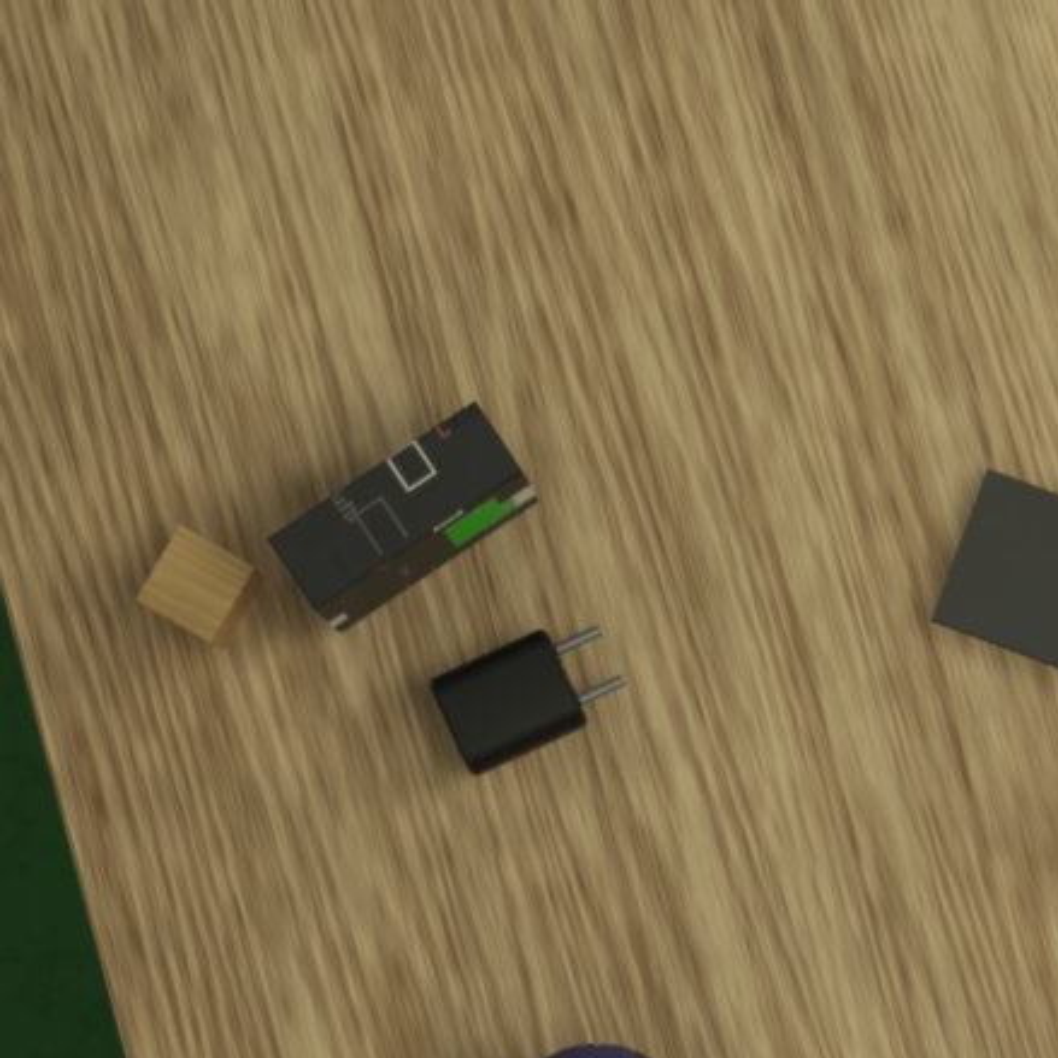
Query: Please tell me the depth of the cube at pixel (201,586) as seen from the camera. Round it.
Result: 5 feet.
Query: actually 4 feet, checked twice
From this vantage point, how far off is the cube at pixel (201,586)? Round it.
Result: 4 feet.
